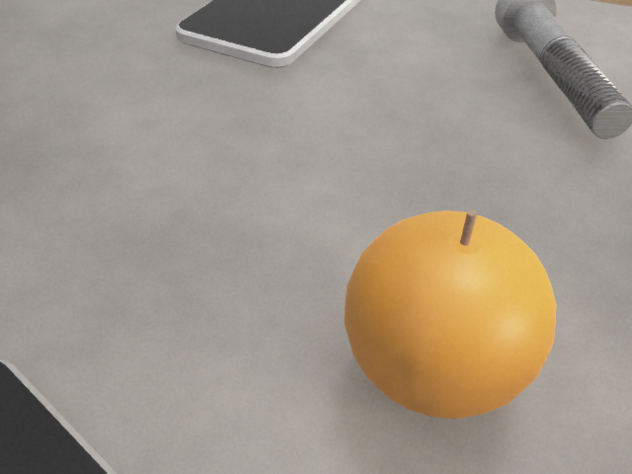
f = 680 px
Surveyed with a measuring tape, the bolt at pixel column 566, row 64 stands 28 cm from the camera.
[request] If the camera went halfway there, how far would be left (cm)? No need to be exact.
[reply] 14 cm
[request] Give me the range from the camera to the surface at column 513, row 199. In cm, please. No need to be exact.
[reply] 24 cm
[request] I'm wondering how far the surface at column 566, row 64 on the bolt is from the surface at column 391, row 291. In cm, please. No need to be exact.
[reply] 18 cm
